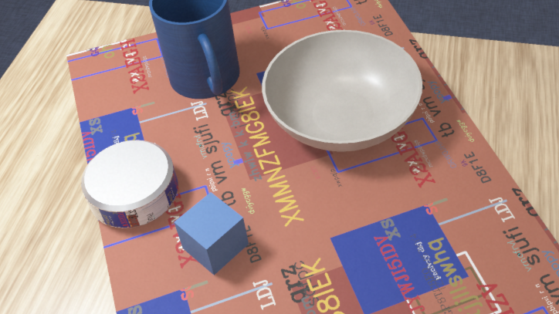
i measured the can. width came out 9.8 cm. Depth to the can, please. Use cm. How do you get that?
Actual size = 9.8 cm (from the question)
Edges: (85, 198), (173, 169)
Apparent size = √((173 - 85)² + (198 - 169)²) = 93 px
Focal length ≈ 720 px
Distance from the camera = focal length · actual size / apparent size = 720 · 9.8 / 93 = 75.9 cm
